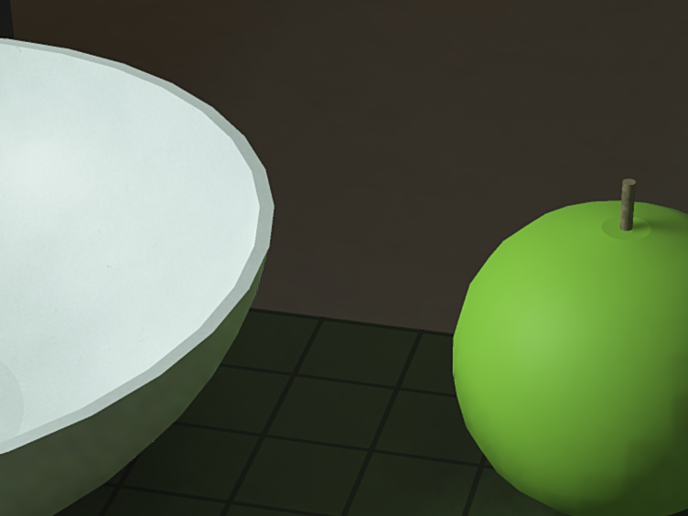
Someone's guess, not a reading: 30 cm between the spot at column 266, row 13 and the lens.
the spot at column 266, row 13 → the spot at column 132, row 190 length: 216.5 cm.
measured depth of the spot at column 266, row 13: 260.8 cm.
